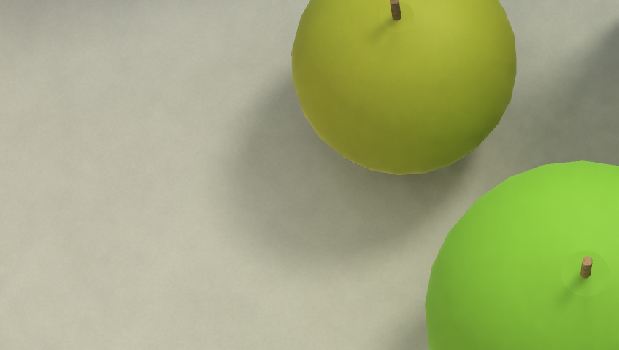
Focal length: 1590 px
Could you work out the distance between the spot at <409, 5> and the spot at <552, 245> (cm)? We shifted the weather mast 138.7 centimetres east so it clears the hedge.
8.5 centimetres.

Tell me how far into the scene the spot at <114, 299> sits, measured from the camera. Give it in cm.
48.6 centimetres.

